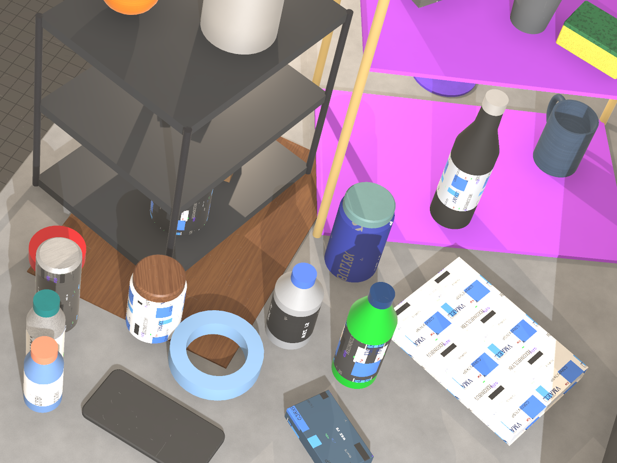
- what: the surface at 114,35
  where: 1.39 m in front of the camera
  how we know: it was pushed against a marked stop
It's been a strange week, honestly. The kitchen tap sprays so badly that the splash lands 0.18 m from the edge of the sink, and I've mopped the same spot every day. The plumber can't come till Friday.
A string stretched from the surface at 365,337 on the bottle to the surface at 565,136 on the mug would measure 0.44 m.
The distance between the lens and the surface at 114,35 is 1.39 m.
